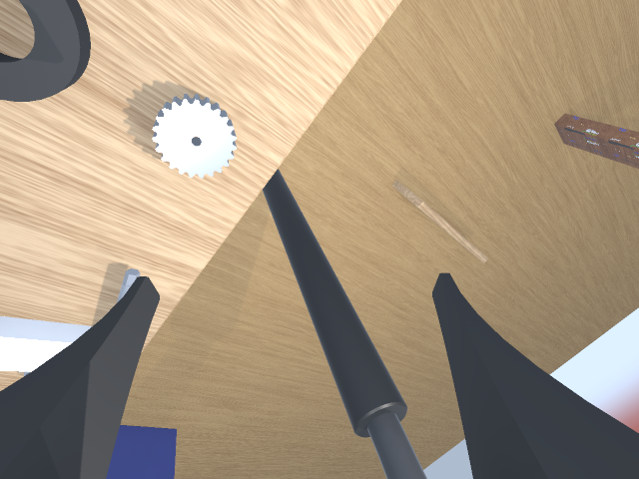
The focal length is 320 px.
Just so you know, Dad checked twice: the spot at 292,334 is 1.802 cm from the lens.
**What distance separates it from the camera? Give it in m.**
Roughly 1.802 meters. The 1.802 cm figure must have the wrong number or unit.

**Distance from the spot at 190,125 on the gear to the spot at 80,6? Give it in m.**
0.069 meters

